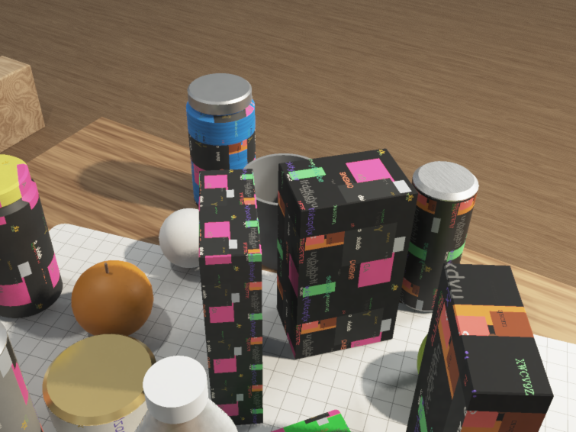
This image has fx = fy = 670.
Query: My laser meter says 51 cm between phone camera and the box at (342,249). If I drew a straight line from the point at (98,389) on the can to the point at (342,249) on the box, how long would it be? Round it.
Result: 21 cm
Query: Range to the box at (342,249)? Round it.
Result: 51 cm
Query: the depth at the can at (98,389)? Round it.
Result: 51 cm
